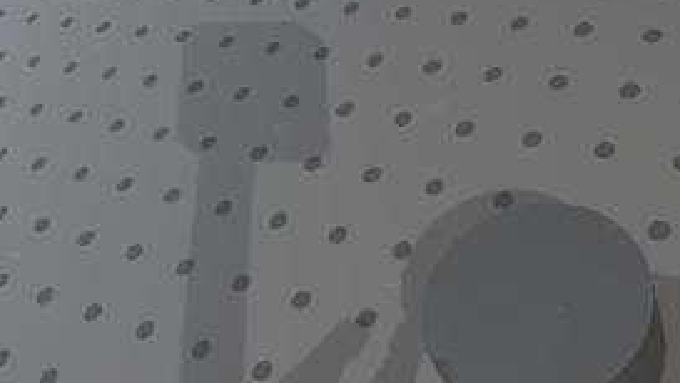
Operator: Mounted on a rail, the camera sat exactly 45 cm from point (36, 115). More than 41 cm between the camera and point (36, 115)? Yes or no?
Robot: yes
